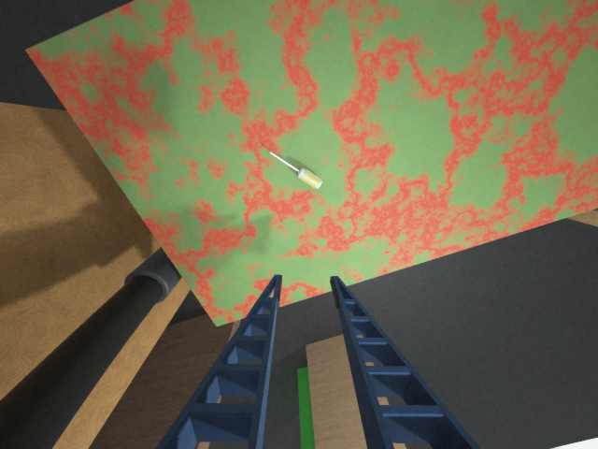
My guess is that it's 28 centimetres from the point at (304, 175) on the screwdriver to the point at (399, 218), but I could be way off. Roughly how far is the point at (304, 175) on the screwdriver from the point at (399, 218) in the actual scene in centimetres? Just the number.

22.6

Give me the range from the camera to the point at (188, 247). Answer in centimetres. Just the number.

43.5

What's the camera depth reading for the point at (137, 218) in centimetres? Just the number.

63.9

